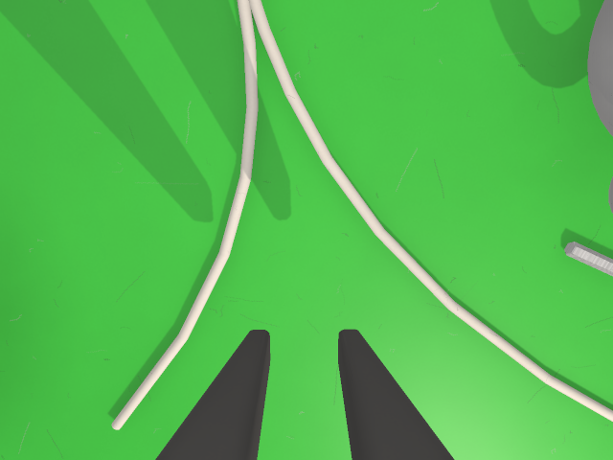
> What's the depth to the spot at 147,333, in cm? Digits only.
16.6
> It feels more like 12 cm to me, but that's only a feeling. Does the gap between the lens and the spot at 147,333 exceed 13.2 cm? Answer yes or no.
yes
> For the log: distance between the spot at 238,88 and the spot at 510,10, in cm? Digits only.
9.6
